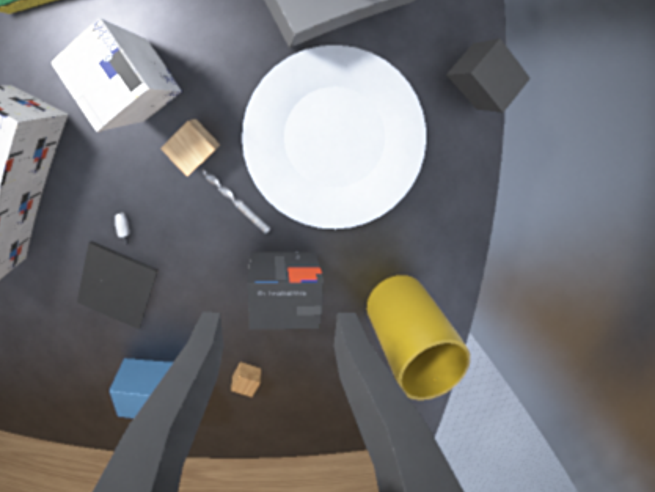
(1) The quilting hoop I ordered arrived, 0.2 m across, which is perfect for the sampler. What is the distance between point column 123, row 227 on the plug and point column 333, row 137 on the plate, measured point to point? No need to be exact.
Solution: 0.21 m
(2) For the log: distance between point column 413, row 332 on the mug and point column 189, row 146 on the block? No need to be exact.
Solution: 0.24 m
